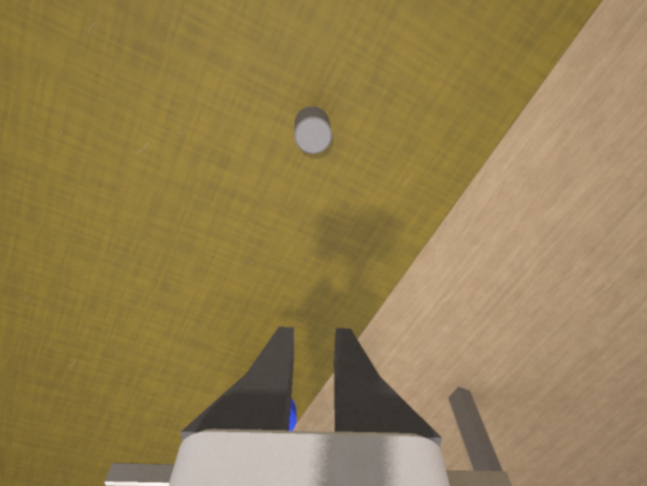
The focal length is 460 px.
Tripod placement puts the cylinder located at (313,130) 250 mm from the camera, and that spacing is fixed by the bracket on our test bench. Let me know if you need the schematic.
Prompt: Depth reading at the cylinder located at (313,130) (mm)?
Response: 250 mm

